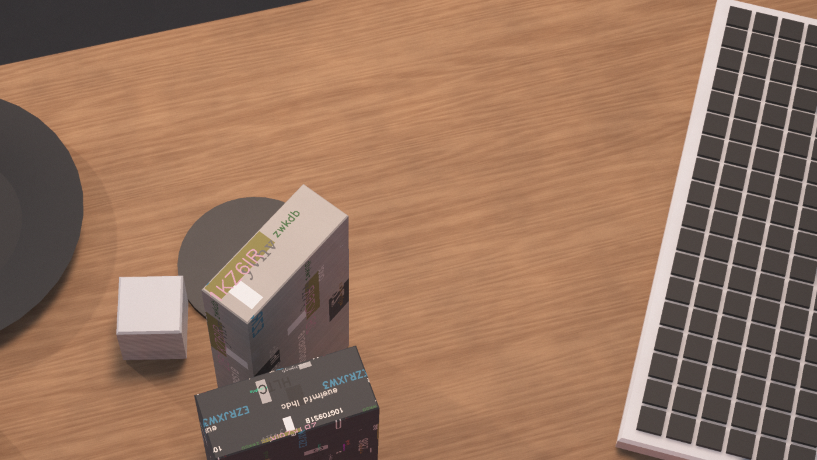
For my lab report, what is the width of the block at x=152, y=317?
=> About 4.3 cm across.
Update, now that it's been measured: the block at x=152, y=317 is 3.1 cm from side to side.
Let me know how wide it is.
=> 3.1 cm
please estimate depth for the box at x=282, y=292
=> The camera is 67.1 cm from the box at x=282, y=292.
